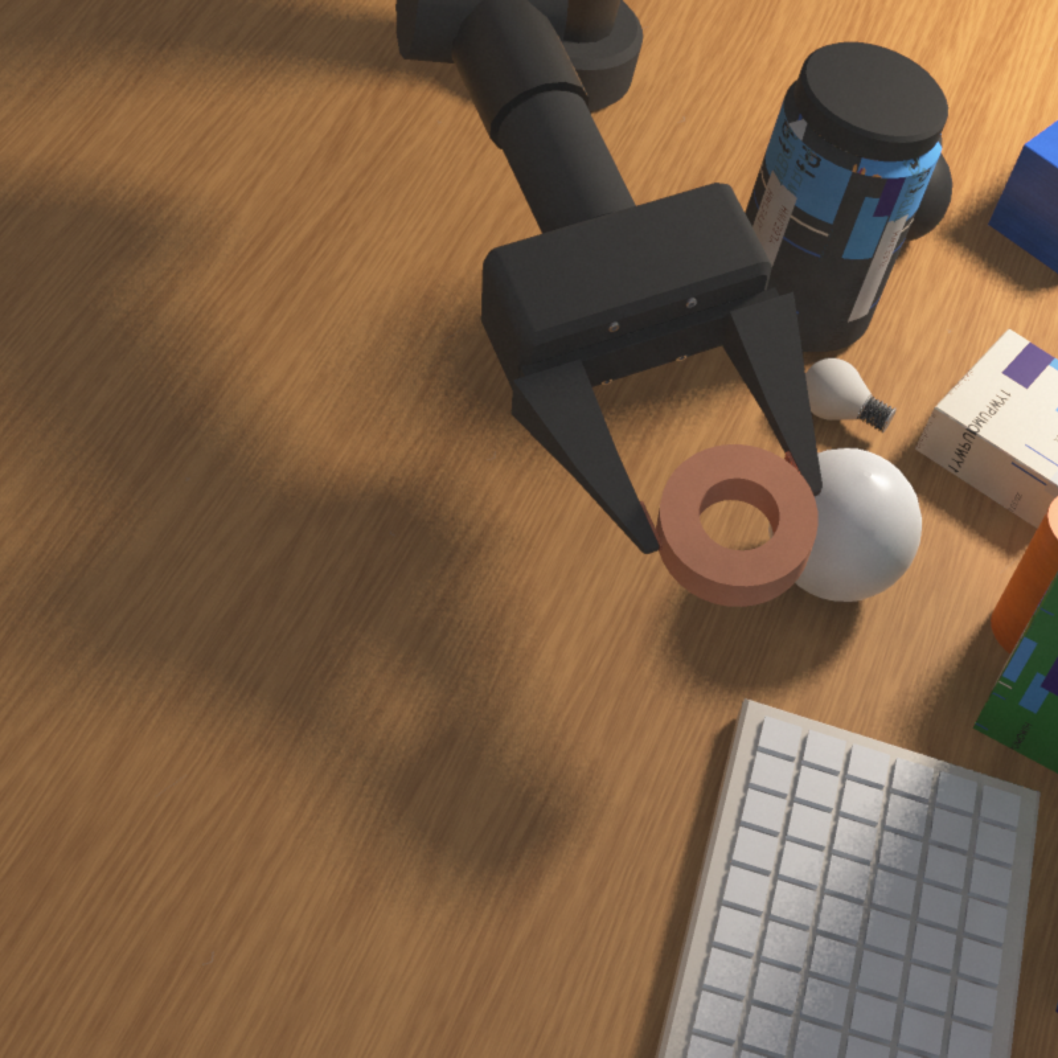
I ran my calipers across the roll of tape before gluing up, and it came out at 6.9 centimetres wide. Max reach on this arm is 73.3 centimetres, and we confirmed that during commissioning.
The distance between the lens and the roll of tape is 98.7 centimetres.
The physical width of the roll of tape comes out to 6.9 centimetres.
